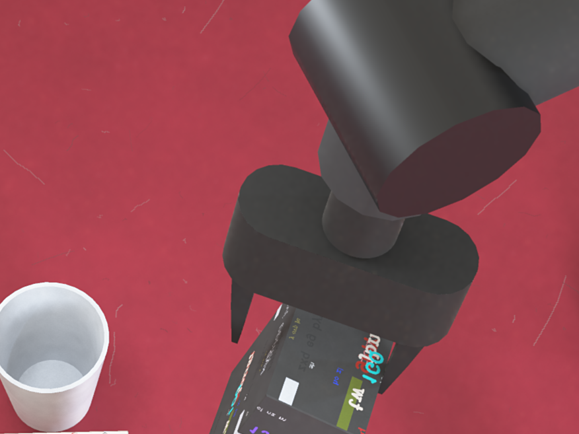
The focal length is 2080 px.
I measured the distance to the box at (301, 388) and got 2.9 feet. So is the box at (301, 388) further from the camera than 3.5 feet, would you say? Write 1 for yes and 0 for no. 0
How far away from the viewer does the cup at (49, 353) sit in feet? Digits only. 3.6
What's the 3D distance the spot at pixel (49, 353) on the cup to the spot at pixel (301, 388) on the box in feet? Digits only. 0.9
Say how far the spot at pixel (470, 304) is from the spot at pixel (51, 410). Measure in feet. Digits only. 0.8
